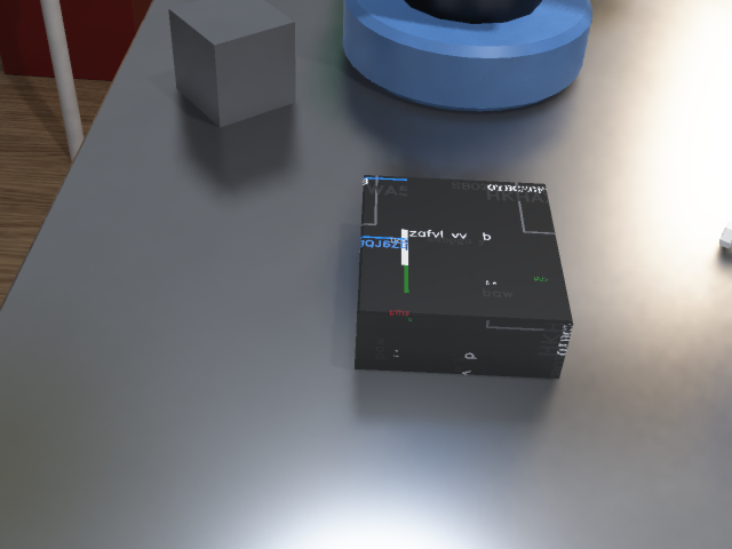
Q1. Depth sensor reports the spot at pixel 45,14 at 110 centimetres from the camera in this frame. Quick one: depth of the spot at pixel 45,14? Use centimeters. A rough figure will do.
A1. 110 centimetres.

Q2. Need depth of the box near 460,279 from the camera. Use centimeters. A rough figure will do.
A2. The camera is 25 centimetres from the box near 460,279.

